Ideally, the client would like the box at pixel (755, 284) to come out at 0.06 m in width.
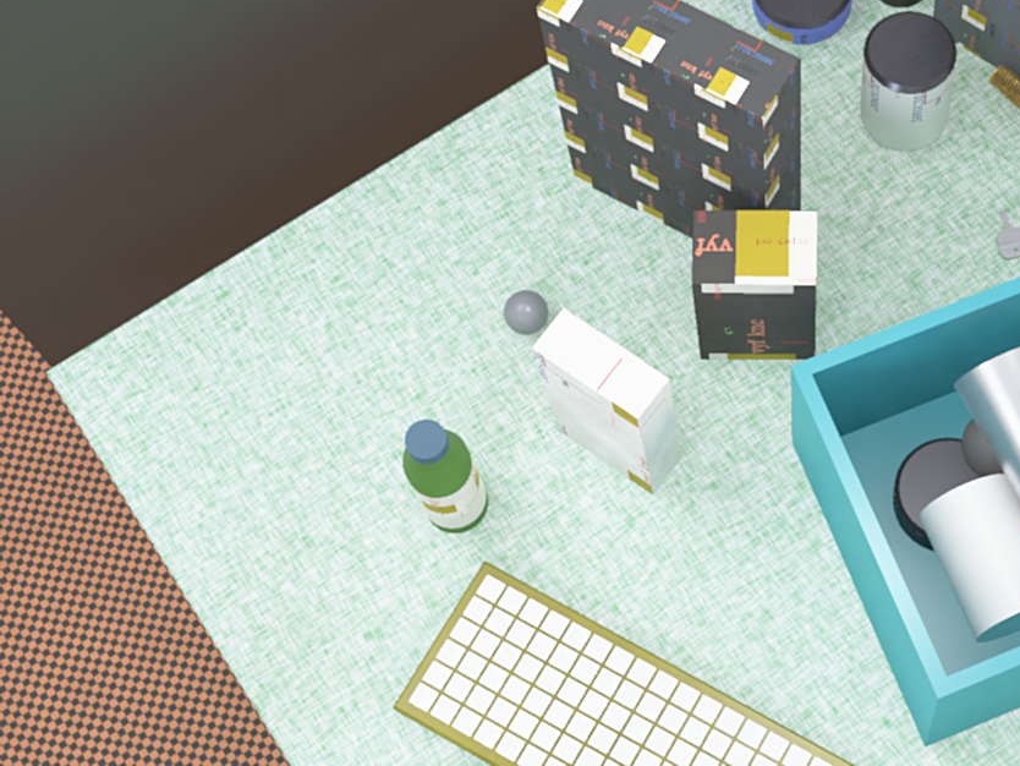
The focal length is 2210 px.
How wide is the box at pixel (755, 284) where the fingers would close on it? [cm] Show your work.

Depth ≈ 162.0 cm
Edges: (691, 285), (816, 285)
Apparent size = 816 − 691 = 125 px
True size = depth × apparent size ÷ focal length = 162.0 × 125 ÷ 2210 = 9.2 cm
